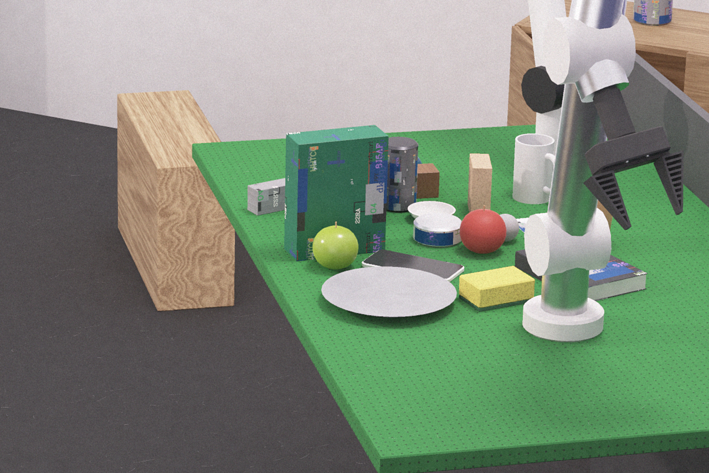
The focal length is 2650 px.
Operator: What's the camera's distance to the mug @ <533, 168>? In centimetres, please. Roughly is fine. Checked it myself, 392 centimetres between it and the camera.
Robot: It's 392 centimetres.
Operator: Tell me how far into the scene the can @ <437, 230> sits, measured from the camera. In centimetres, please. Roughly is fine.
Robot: 375 centimetres.
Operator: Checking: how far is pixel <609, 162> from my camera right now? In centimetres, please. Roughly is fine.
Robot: 318 centimetres from the camera.
